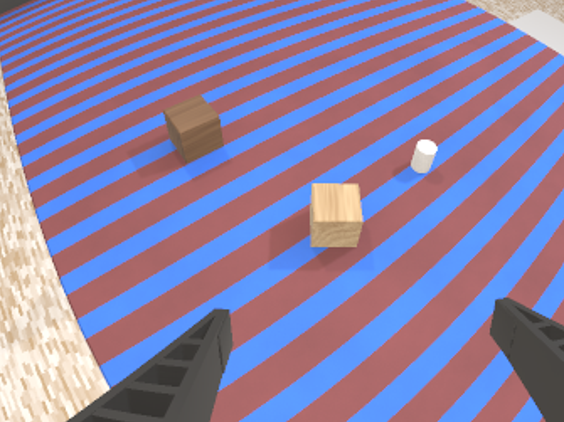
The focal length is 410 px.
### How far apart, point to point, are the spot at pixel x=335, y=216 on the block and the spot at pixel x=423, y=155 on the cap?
10.1 centimetres

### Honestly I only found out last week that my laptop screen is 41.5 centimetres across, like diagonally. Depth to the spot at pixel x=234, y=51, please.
42.8 centimetres

